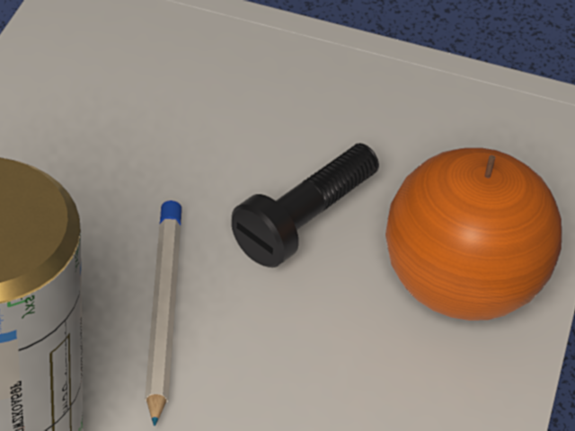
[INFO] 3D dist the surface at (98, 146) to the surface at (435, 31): 0.635 m
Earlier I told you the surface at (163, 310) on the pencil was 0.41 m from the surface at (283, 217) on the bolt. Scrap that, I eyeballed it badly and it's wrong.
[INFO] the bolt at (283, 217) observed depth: 0.651 m
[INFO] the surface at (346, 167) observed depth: 0.684 m
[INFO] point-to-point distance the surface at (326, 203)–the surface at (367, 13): 0.655 m
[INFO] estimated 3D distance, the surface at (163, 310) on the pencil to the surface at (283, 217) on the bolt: 0.062 m
